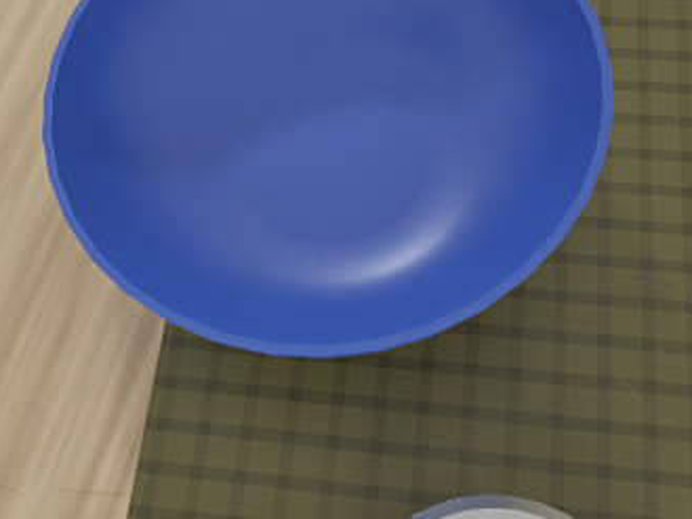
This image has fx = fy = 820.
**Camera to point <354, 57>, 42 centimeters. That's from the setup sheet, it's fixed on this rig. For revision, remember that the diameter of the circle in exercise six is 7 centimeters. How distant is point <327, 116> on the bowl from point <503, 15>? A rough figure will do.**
approx. 10 centimeters

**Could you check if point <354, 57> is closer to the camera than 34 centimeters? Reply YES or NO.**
NO

